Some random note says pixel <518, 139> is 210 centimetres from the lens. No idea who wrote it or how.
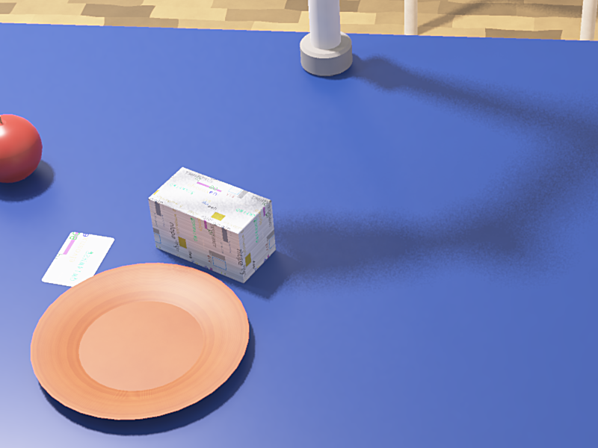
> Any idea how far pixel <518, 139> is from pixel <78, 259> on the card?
55 centimetres
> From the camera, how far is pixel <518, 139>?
169 centimetres
